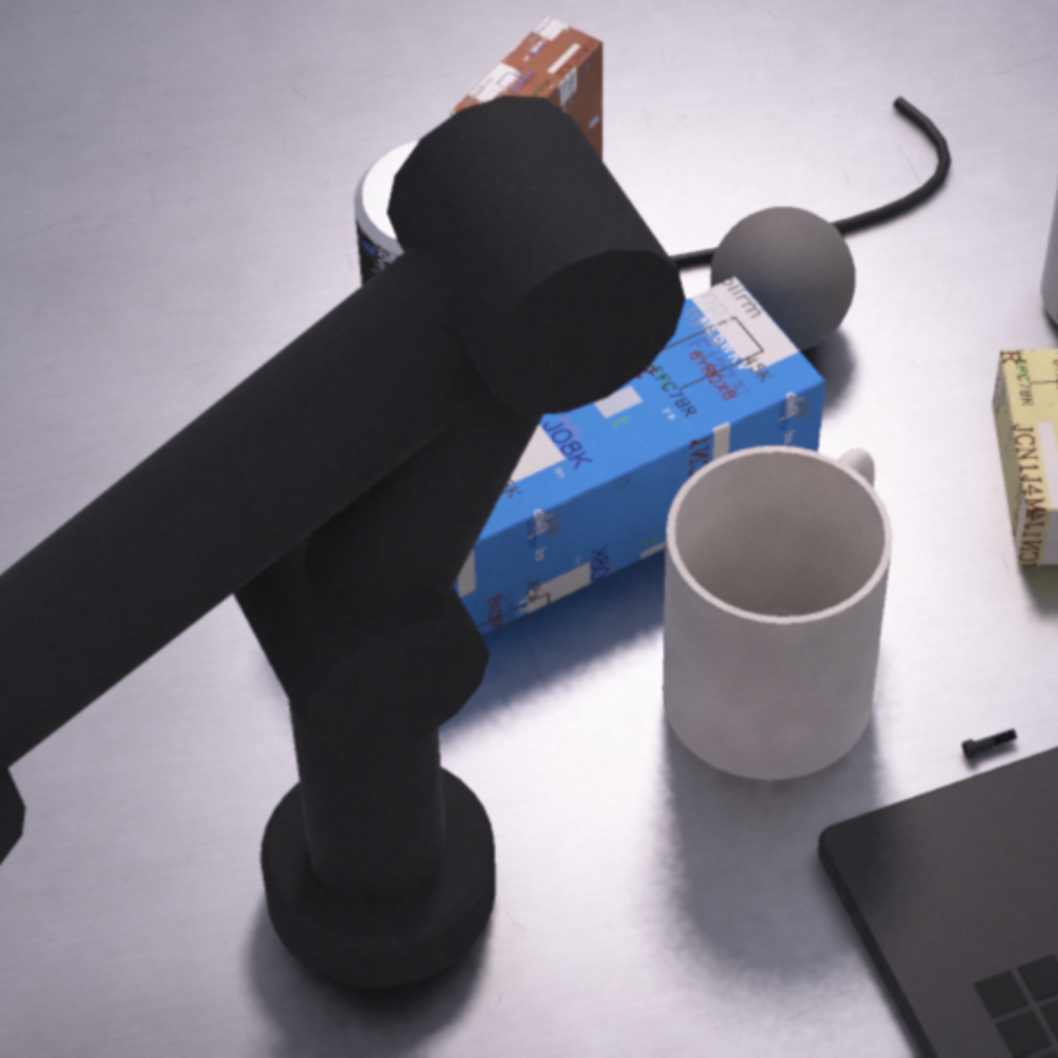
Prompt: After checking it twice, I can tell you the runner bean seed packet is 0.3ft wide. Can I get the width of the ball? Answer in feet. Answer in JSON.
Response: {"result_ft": 0.2}

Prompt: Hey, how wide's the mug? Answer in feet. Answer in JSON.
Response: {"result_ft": 0.3}

